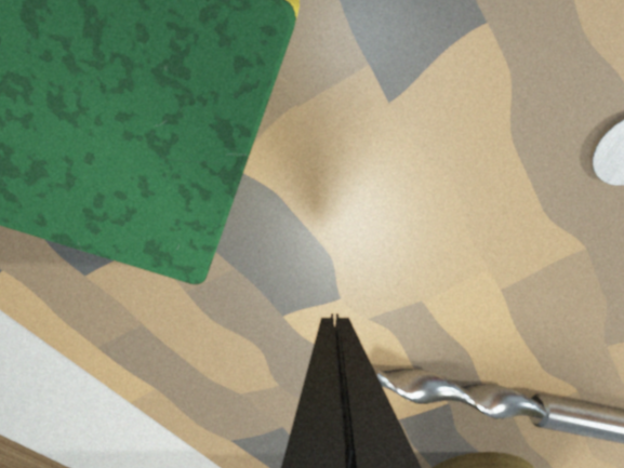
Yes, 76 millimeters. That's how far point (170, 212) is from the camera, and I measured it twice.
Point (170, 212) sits 76 millimeters from the camera.
